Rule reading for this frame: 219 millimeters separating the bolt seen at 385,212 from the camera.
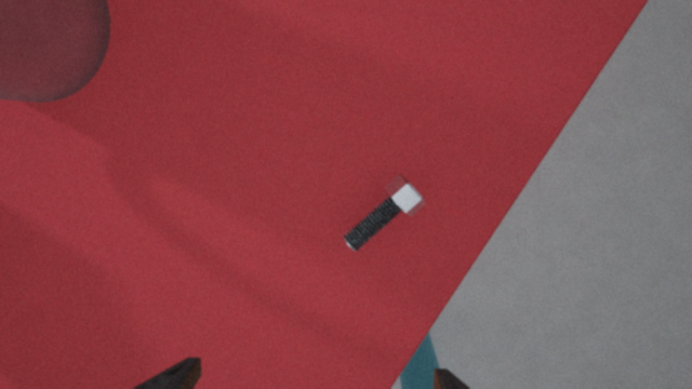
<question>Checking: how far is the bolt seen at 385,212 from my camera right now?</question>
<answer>219 millimeters</answer>
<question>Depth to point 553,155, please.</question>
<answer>1006 millimeters</answer>
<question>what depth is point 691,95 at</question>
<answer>971 millimeters</answer>
